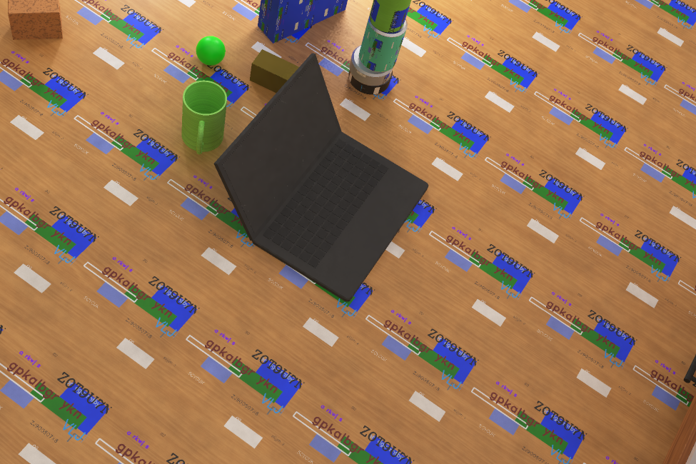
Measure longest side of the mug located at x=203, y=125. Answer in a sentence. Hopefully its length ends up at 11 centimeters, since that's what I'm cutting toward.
The span of the mug located at x=203, y=125 along its longest direction is 13 centimeters.
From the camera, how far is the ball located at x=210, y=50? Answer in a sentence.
The distance from the camera to the ball located at x=210, y=50 is 182 centimeters.
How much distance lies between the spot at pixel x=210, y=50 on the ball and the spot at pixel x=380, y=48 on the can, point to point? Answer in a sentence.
The segment joining the spot at pixel x=210, y=50 on the ball and the spot at pixel x=380, y=48 on the can has a length of 33 centimeters.
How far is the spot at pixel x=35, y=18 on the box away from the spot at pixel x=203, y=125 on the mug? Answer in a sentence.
Measured in 3D, the distance from the spot at pixel x=35, y=18 on the box to the spot at pixel x=203, y=125 on the mug is 41 centimeters.
